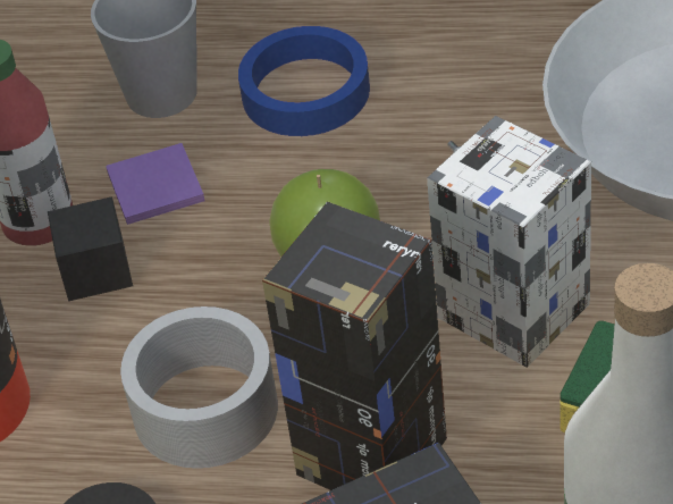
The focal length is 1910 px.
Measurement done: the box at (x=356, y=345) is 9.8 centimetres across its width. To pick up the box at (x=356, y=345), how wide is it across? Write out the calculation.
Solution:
Actual span: about 9.8 cm (your figure)
There's nothing to calculate: the width is 9.8 cm.
